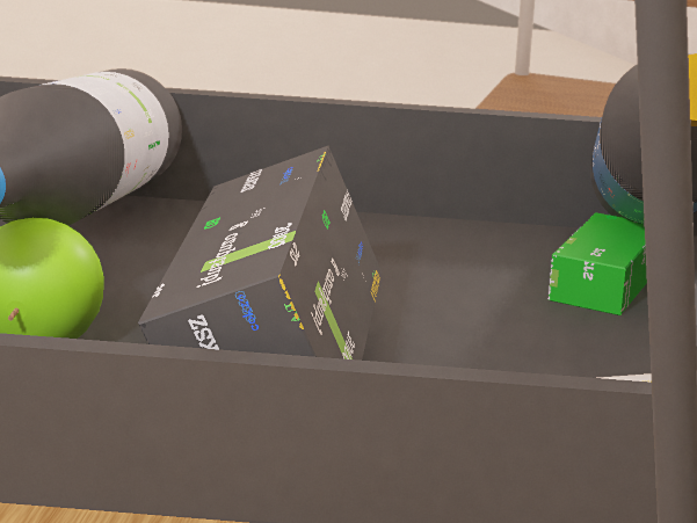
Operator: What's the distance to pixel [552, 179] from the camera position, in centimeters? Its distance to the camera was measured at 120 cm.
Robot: 120
